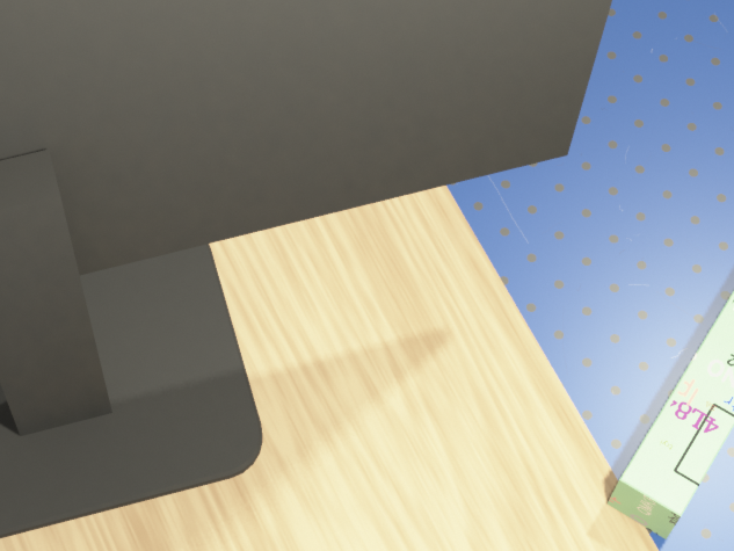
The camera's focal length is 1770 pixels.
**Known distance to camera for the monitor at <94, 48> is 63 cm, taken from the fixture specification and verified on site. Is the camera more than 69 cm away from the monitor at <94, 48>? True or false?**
False

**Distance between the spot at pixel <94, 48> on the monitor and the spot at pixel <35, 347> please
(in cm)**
20 cm

